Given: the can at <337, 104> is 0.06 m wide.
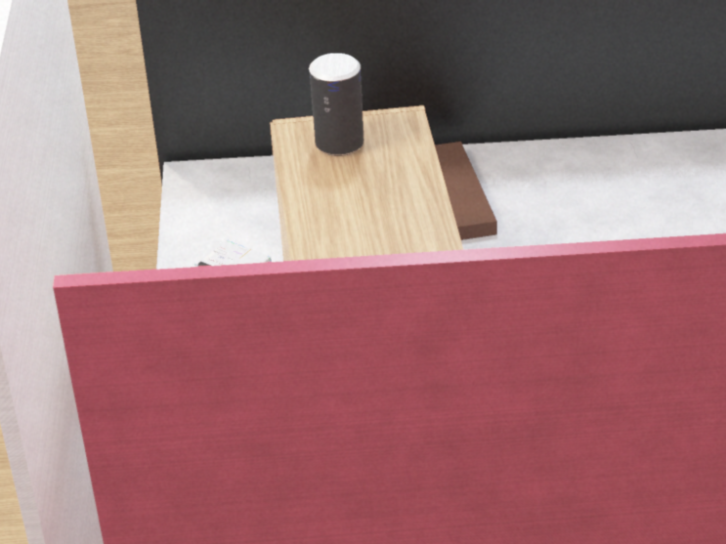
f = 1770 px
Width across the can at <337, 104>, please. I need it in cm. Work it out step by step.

Real size = 6.0 cm (given)
Answer: 6.0 cm
